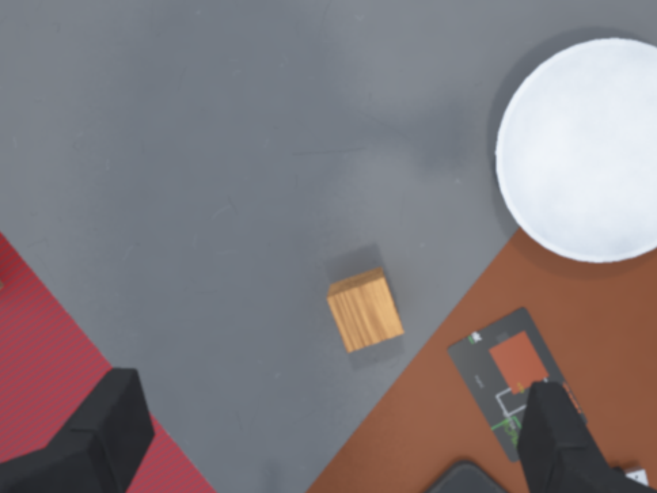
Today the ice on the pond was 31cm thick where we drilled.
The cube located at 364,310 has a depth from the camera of 25cm.
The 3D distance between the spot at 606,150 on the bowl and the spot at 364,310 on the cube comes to 16.3cm.
